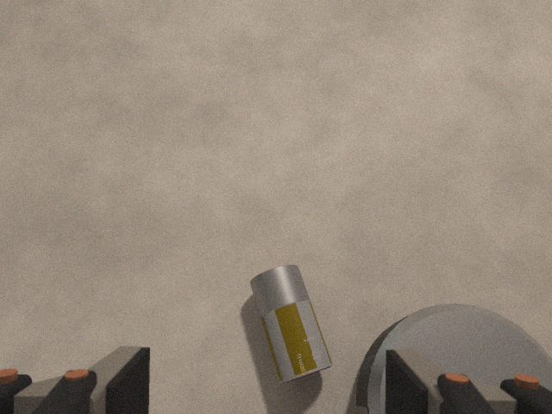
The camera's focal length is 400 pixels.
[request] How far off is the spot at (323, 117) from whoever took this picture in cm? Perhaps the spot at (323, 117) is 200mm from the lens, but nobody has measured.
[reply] The depth is 26.3 centimetres.
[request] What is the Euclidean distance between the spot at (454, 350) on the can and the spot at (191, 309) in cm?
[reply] Roughly 12.7 centimetres in a straight line.
